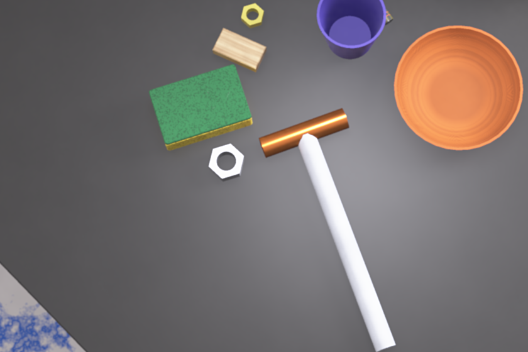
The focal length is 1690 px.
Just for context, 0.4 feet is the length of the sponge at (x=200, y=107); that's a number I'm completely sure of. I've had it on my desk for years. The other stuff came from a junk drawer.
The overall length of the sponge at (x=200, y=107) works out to 0.4 feet.
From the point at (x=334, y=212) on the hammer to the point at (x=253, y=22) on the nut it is 1 foot.
